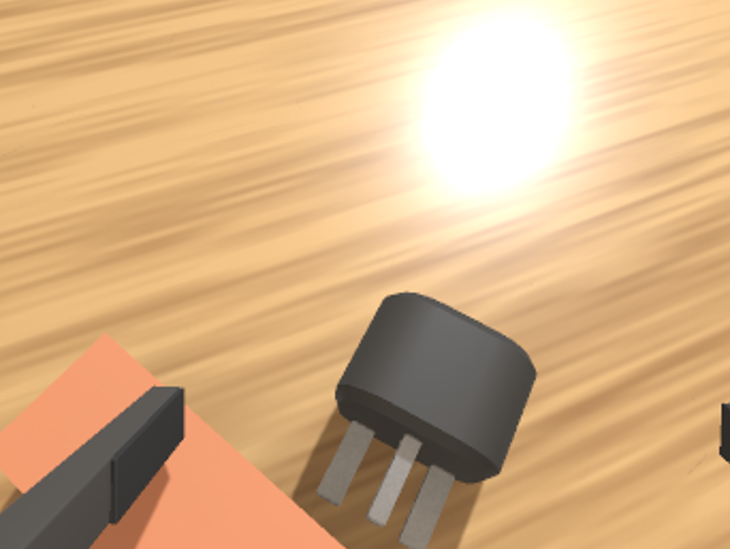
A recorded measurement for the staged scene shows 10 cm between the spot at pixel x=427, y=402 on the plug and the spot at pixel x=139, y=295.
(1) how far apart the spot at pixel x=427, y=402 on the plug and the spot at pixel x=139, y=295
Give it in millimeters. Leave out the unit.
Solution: 100
